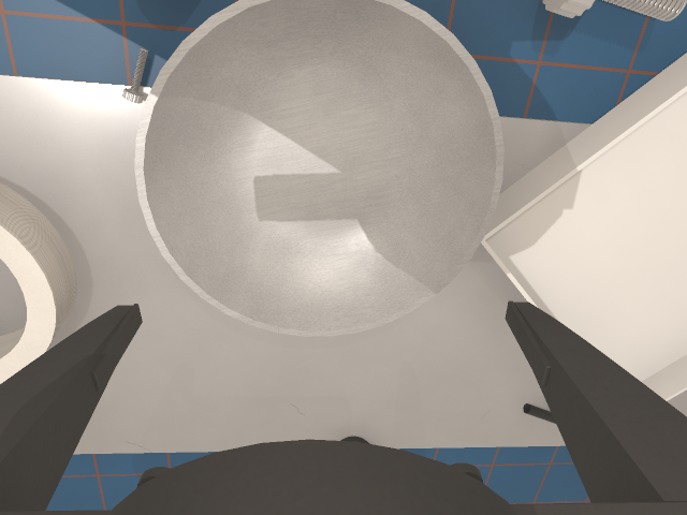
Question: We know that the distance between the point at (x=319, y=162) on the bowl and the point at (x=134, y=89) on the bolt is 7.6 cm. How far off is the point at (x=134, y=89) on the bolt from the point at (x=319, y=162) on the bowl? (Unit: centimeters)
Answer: 7.6

